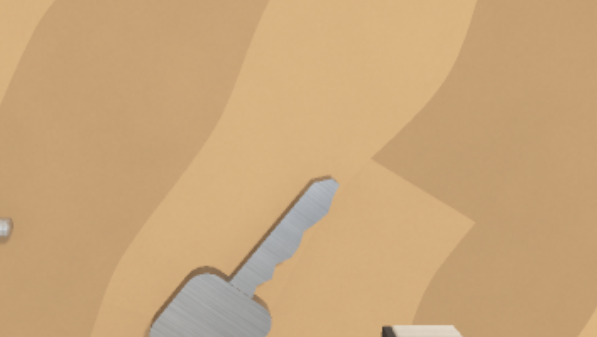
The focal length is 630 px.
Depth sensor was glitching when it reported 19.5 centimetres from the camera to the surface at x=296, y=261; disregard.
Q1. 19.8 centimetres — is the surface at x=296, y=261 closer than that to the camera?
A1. Yes.

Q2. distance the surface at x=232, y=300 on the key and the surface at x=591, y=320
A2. About 8.5 centimetres.

